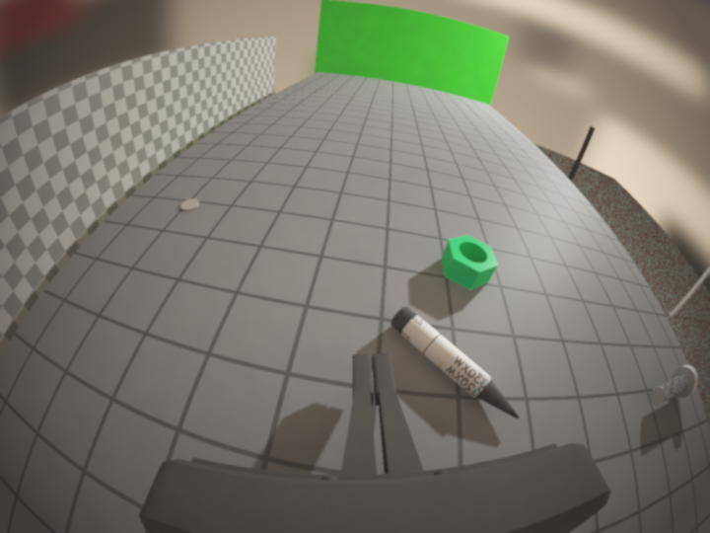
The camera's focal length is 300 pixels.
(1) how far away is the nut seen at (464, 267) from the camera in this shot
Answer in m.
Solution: 0.21
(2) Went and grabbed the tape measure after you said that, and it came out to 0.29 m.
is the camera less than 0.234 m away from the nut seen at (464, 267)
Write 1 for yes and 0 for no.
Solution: 0
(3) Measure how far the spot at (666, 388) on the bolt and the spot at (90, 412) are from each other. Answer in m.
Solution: 0.562
